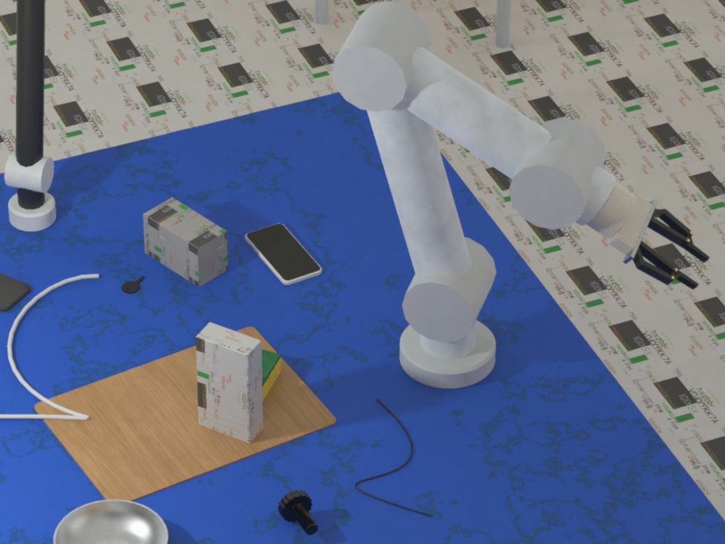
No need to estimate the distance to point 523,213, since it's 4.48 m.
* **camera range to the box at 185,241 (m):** 4.89
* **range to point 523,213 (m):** 4.48
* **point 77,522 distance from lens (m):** 4.47
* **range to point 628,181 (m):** 6.18
